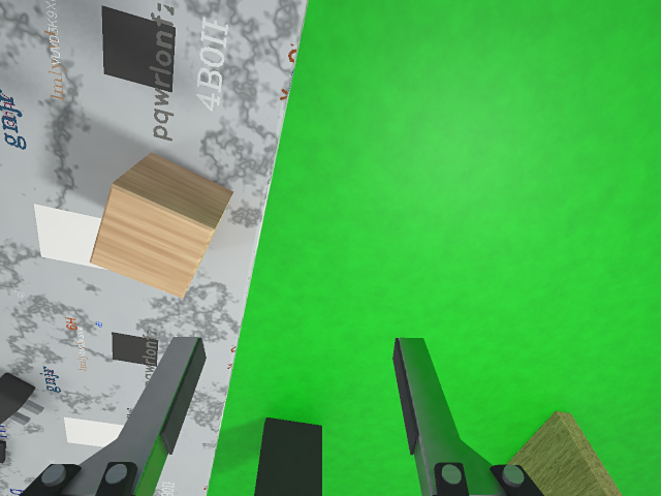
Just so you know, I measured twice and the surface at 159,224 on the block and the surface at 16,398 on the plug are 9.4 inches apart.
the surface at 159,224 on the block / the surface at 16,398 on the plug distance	9.4 inches.
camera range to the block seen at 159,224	7.2 inches.
